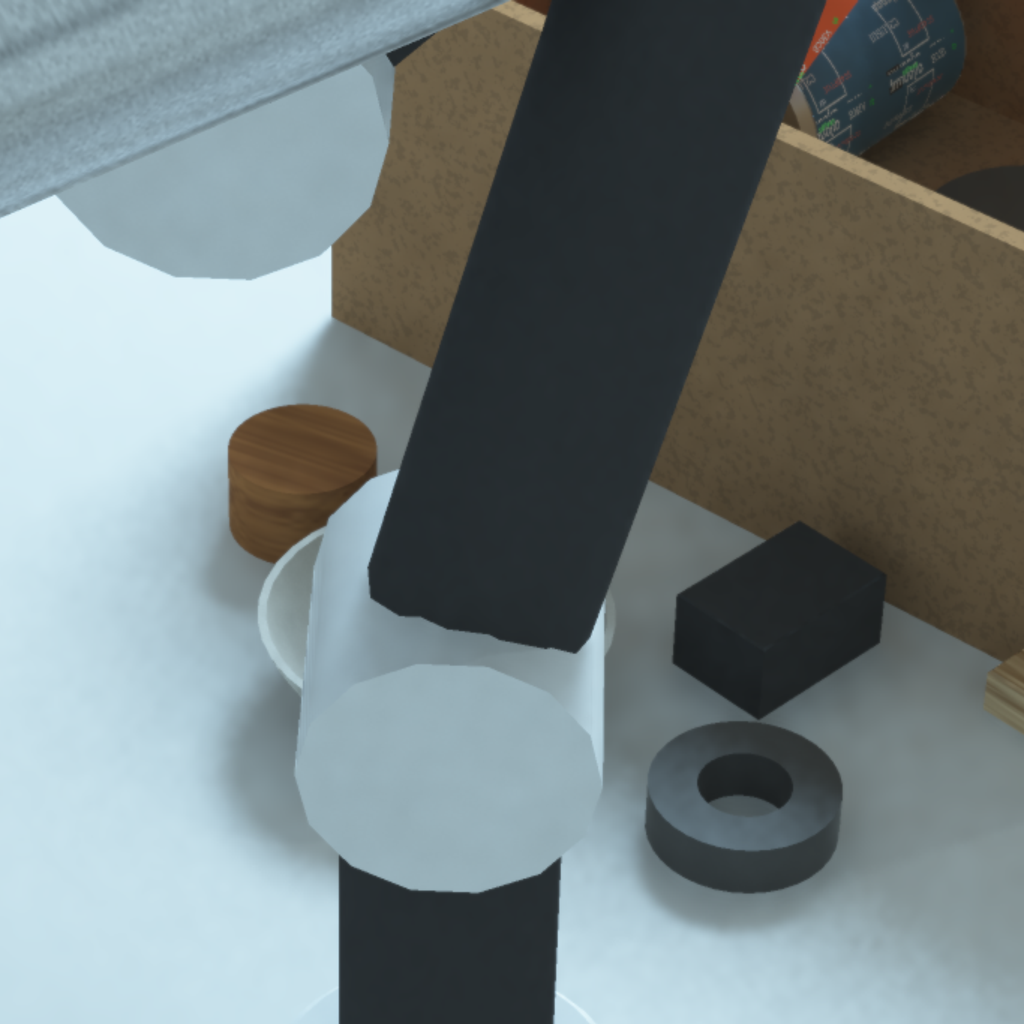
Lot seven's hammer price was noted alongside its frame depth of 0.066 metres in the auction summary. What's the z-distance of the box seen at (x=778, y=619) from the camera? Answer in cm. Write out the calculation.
Real span ≈ 5.2 cm
Opposite edges: (739, 556), (819, 681)
Apparent span = sqrt((819 - 739)^2 + (681 - 556)^2) = 148 px
Focal length ≈ 4300 px
Distance from the camera = focal length * real span / apparent span = 4300 * 5.2 / 148 = 151.1 cm
